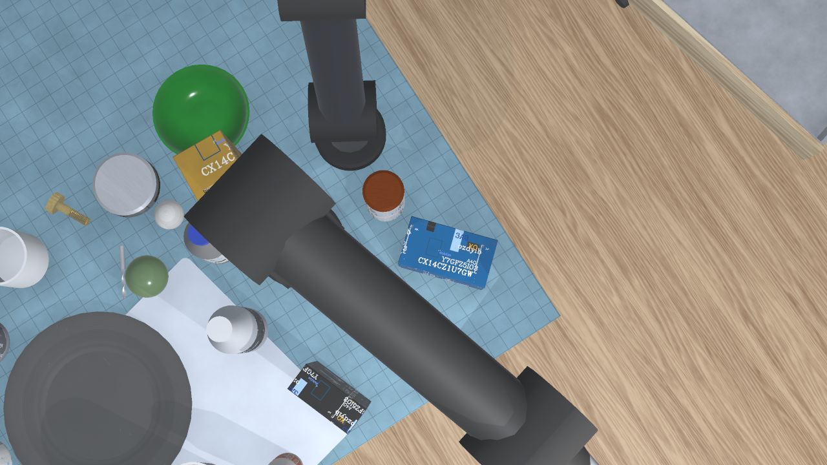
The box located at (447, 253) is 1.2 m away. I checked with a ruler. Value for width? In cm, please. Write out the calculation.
Distance from the camera = 120.0 cm (as stated)
Opposite edges: (440, 278), (454, 228)
Apparent size = √((454 − 440)² + (278 − 228)²) = 52 px
Focal length ≈ 1220 px
Real size = distance from the camera × apparent size ÷ focal length = 120.0 × 52 ÷ 1220 = 5.1 cm
